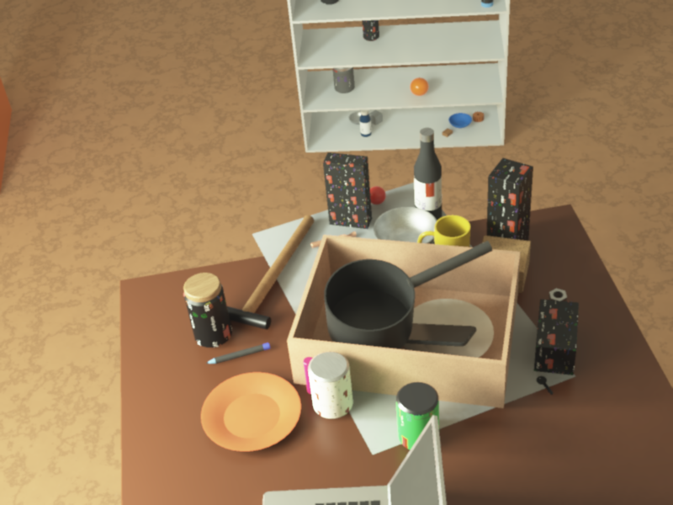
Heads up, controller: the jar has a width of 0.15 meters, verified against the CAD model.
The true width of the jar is 0.15 meters.
